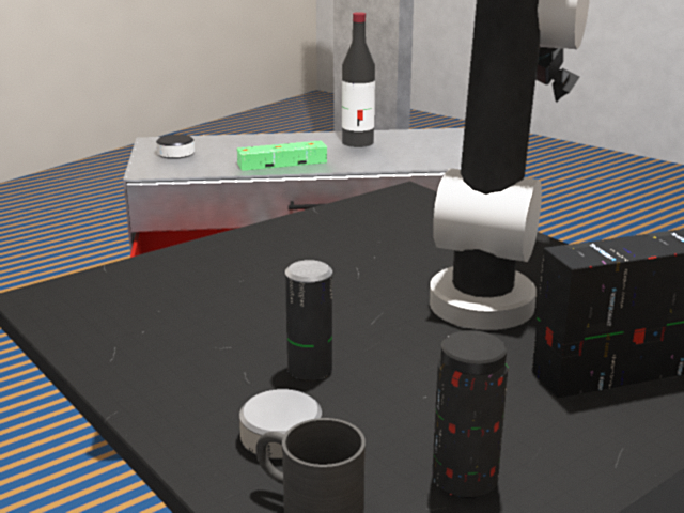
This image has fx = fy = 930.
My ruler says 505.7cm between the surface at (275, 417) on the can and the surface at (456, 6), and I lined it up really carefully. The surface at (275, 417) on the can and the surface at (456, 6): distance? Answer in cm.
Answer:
505.7
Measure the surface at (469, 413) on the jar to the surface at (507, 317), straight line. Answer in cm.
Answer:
49.2
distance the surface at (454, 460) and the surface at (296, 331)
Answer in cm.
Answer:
36.2
